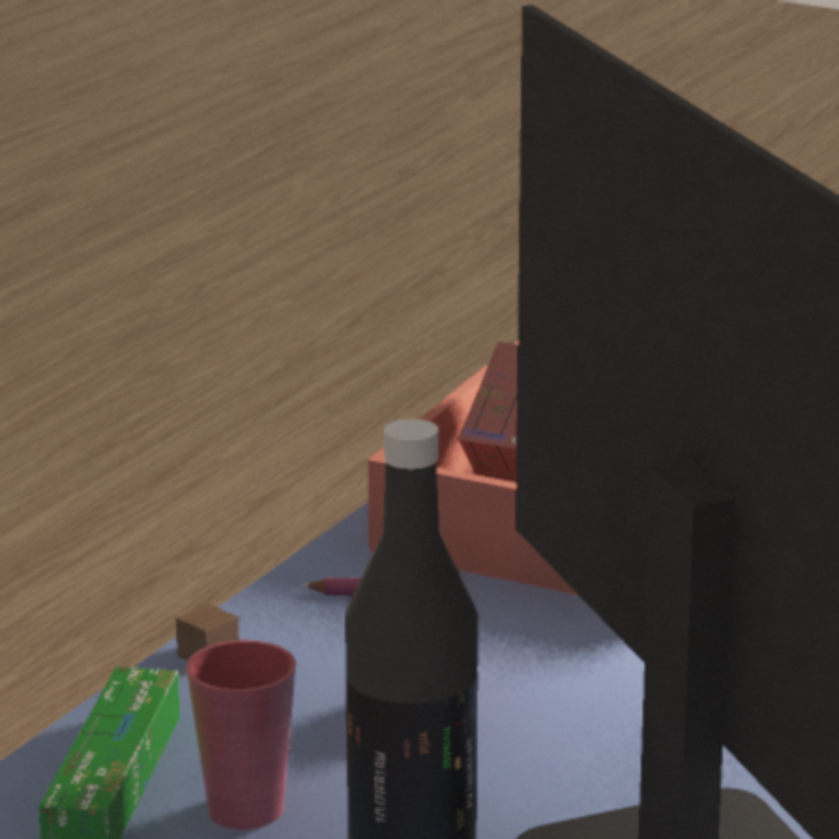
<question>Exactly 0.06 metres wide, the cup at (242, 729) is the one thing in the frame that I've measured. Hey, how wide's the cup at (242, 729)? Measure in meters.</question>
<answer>0.06 metres</answer>
